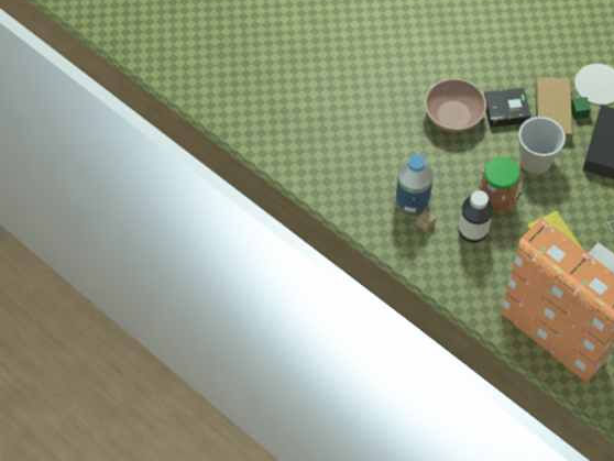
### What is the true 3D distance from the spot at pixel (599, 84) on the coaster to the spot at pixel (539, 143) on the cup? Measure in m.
0.2 metres

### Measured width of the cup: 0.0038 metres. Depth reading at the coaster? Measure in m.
2.52 metres

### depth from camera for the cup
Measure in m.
2.43 metres

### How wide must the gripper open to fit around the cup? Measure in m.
It looks closer to 0.08 metres, so I'd double-check that 0.0038 metres.

